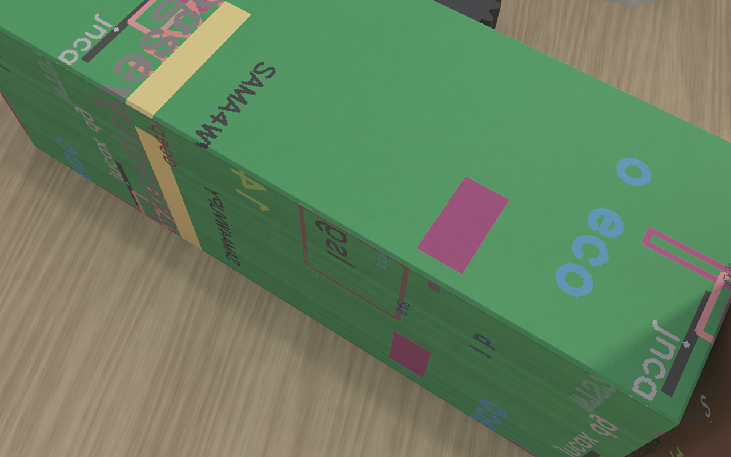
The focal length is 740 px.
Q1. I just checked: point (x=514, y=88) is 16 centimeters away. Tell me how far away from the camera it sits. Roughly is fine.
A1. 16 centimeters

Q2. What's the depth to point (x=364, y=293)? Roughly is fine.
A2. 16 centimeters

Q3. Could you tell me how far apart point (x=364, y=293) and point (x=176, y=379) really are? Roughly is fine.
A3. 6 centimeters

